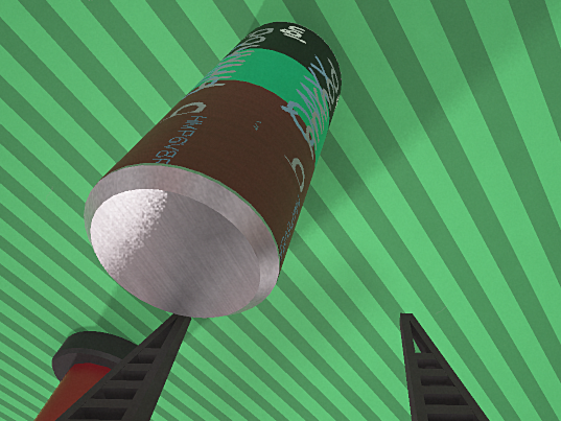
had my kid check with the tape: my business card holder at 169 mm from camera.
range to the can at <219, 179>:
111 mm
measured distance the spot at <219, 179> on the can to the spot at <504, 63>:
156 mm
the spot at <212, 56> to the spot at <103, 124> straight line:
82 mm
